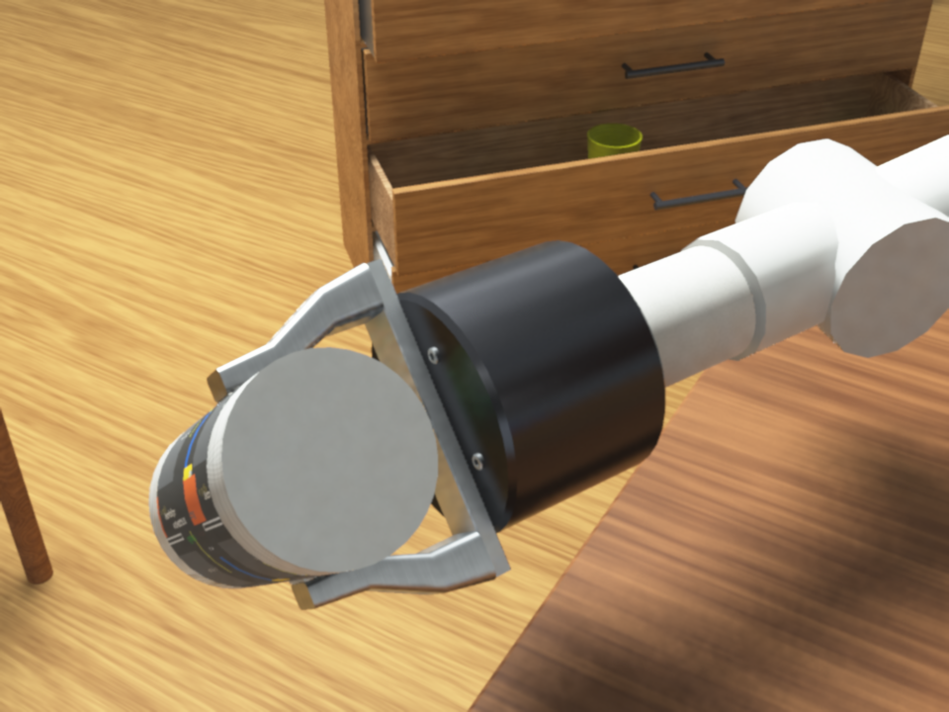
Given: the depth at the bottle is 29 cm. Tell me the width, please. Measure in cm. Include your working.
Distance from the camera = 29.0 cm (from the question)
Edges: (273, 362), (309, 577)
Size in pixels = √((309 - 273)² + (577 - 362)²) = 218 px
Focal length ≈ 1140 px
Real size = distance from the camera × size in pixels / focal length = 29.0 × 218 / 1140 = 5.5 cm
